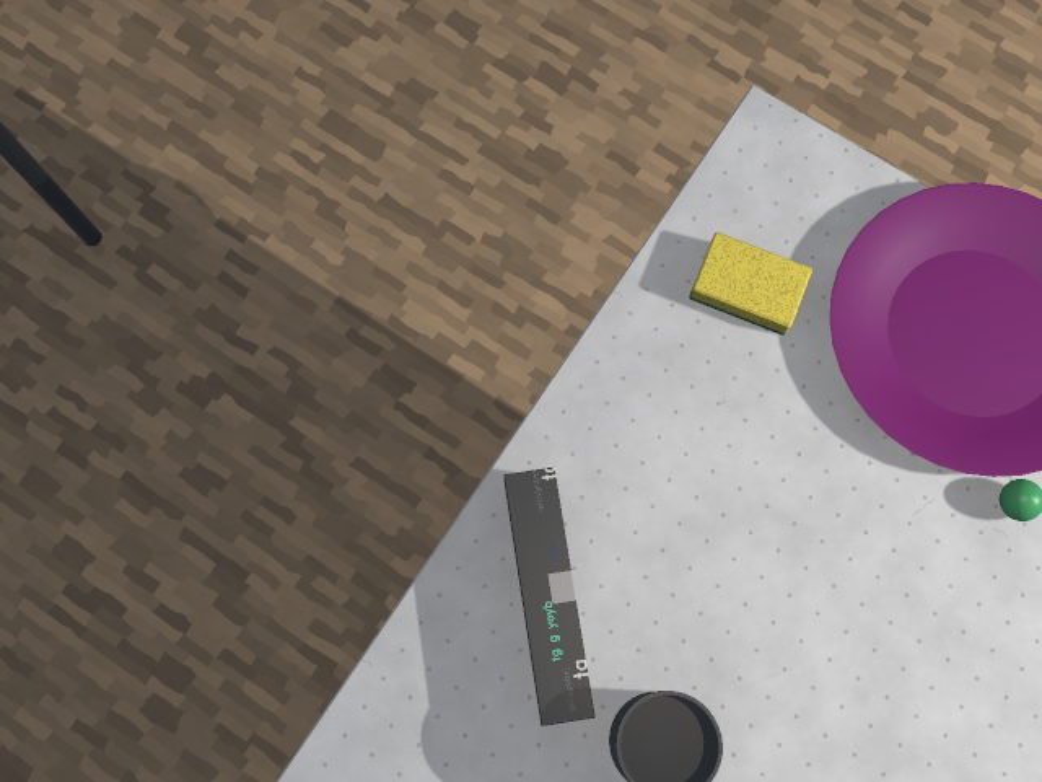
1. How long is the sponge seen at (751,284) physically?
Maybe 3.5 in.
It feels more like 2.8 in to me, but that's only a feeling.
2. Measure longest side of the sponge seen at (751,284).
around 3.5 in
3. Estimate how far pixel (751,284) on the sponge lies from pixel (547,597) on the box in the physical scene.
About 12.7 in.
